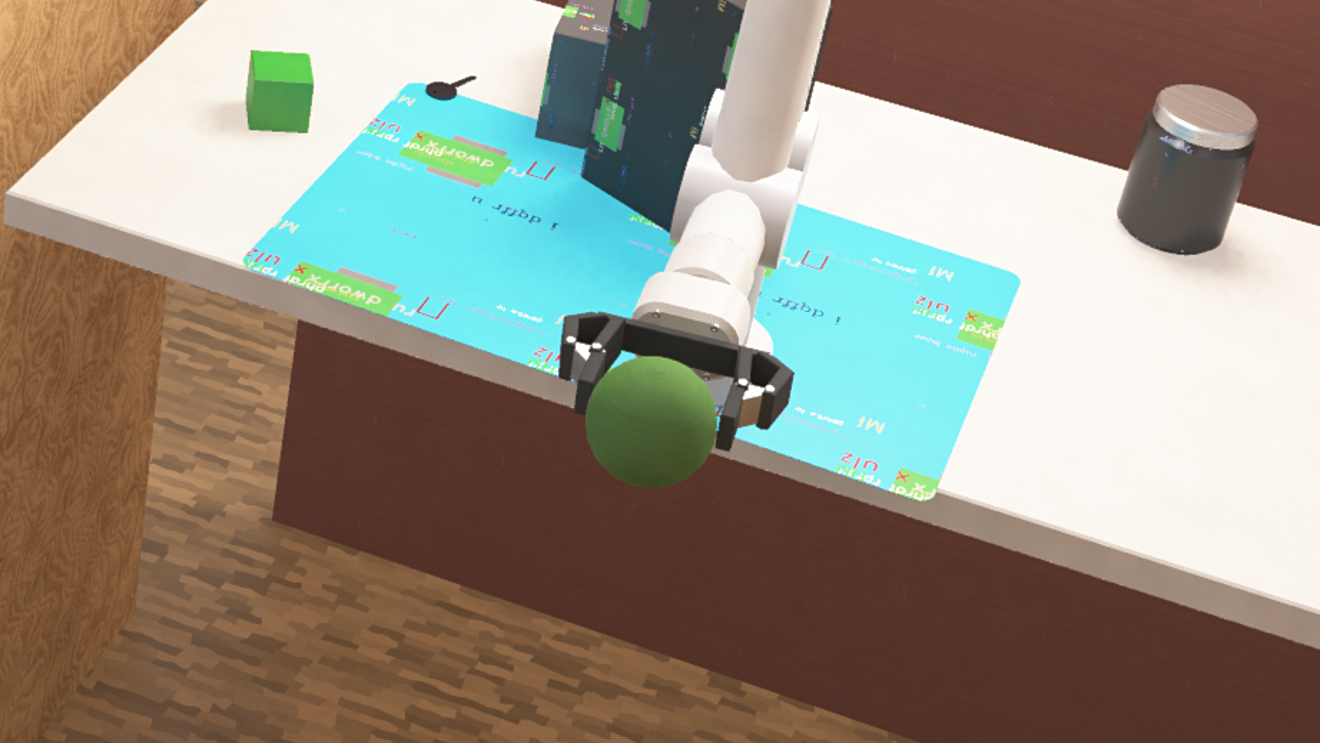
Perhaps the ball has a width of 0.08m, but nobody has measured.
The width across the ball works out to 0.07m.
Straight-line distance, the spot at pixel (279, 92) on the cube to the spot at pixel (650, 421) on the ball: 0.63m.
